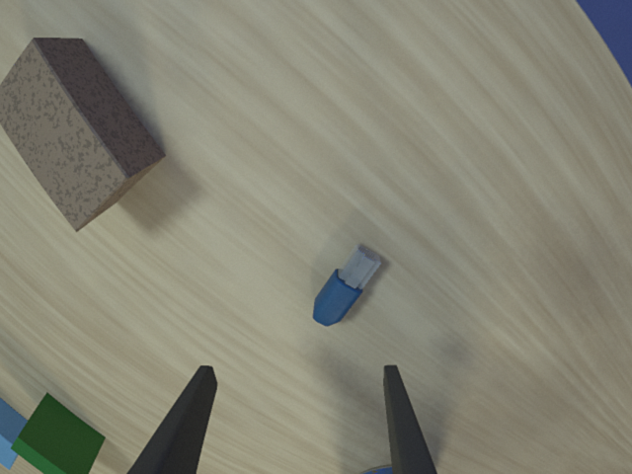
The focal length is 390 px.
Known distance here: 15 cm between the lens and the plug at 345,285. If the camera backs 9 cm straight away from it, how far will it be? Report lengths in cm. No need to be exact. 24
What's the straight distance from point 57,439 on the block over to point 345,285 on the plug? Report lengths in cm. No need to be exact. 21
